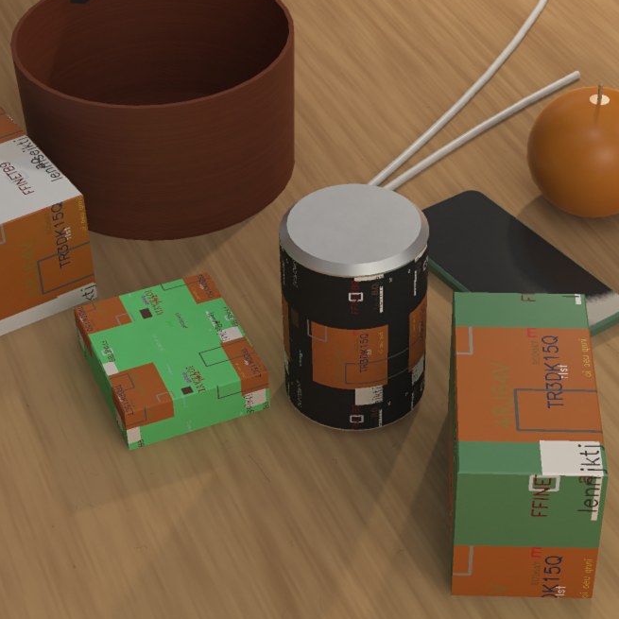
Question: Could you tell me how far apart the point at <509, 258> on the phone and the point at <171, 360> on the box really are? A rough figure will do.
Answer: approx. 0.22 meters

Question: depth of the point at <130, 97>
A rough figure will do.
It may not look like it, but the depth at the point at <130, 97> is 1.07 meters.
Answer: 1.07 meters

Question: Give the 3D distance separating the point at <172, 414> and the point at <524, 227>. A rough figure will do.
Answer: approx. 0.26 meters

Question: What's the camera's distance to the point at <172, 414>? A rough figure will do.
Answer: approx. 0.81 meters

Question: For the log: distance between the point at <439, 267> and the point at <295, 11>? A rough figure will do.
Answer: approx. 0.33 meters

